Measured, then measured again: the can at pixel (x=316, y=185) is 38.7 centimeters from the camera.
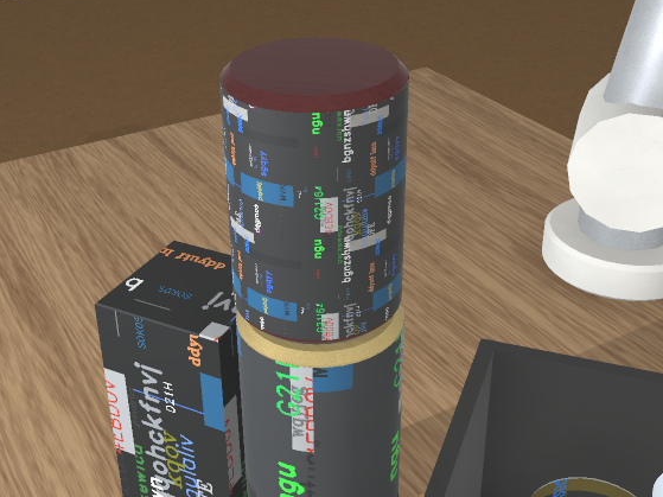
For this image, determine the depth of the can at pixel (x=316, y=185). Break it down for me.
Distance ≈ 38.7 cm (as stated)
Answer: 38.7 cm
